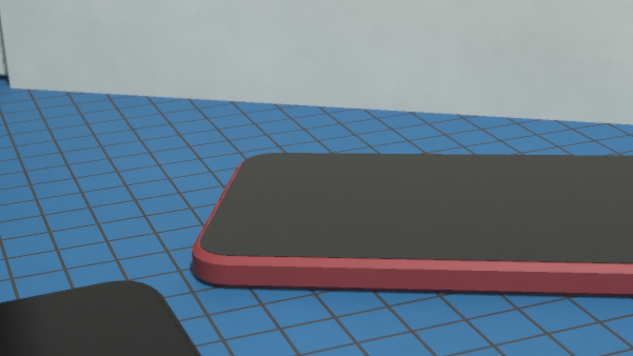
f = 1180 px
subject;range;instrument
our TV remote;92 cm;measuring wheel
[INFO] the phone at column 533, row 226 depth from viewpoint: 28.4 cm
